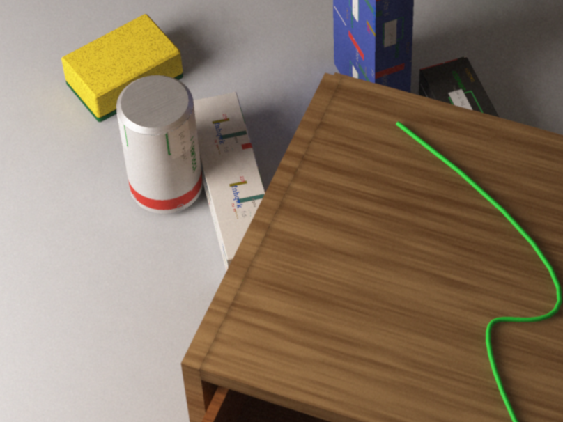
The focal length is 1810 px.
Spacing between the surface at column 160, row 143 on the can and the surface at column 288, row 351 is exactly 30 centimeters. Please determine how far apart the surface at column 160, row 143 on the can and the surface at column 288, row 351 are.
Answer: According to the information above, 30 centimeters.
